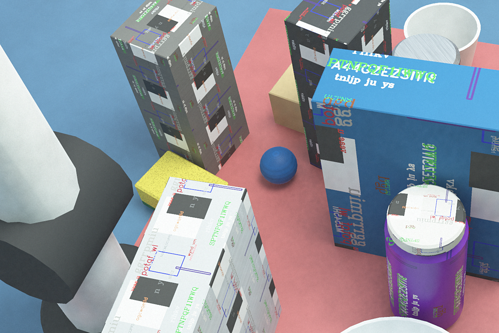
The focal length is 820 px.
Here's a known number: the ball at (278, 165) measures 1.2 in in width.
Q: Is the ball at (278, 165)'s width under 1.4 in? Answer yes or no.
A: Yes
